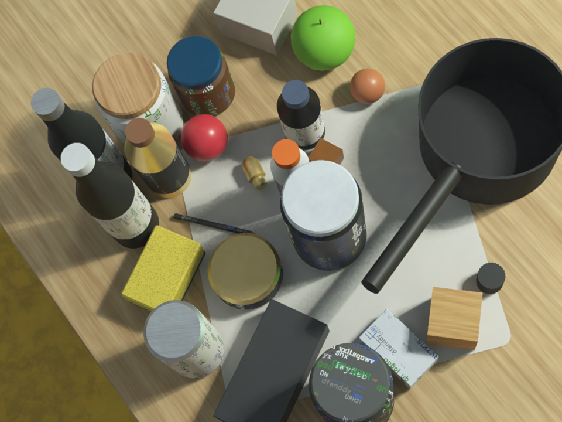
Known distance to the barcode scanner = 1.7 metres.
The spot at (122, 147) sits 1.237 metres from the camera.
